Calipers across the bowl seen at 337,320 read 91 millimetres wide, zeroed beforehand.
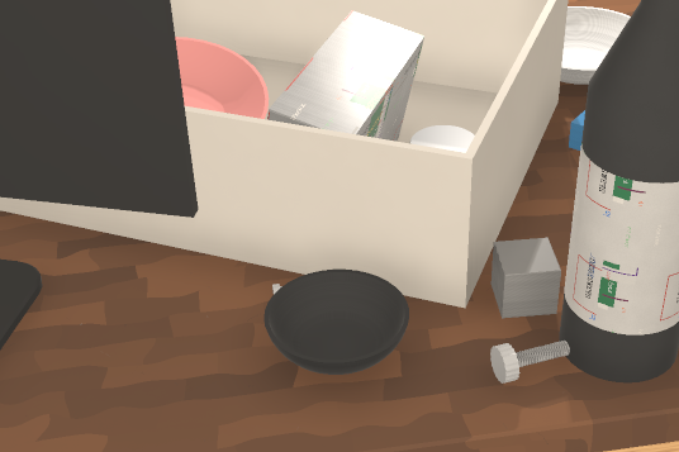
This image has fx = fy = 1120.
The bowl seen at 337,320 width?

91 millimetres

